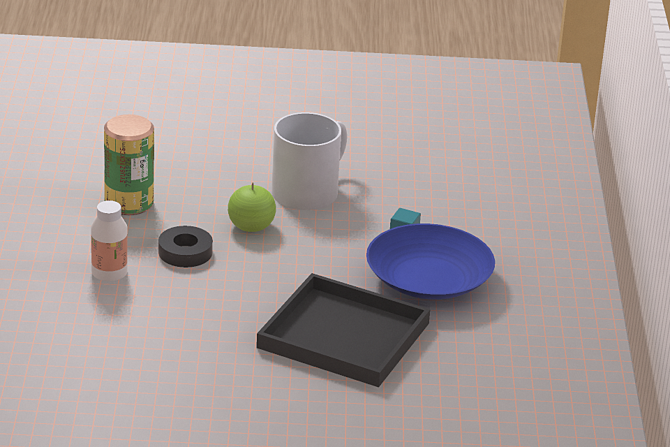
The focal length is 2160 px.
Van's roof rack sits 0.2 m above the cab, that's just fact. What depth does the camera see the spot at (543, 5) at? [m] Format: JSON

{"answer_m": 5.12}

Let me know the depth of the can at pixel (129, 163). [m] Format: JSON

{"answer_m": 2.84}

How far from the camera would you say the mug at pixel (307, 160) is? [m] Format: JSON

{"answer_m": 2.88}

